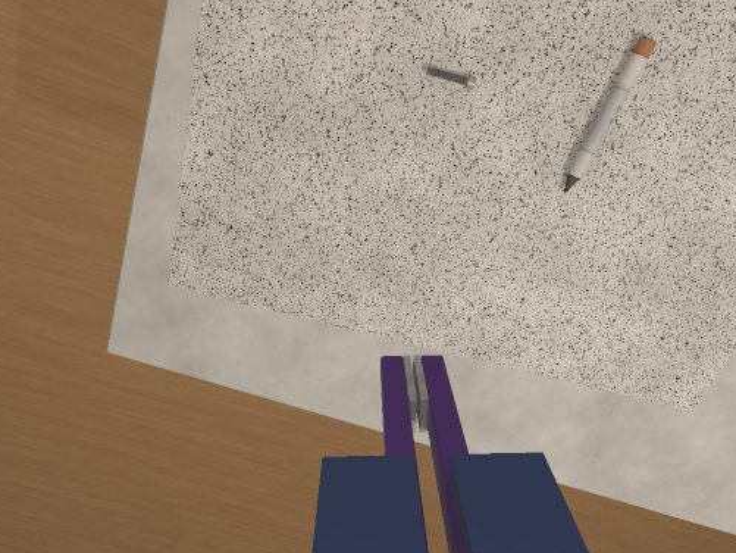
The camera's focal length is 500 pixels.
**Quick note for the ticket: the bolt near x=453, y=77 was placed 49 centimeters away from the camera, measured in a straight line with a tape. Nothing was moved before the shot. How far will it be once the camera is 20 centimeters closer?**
Going by the figure you gave, it's 29 centimeters.

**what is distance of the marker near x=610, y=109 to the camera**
Depth: 49.6 centimeters.

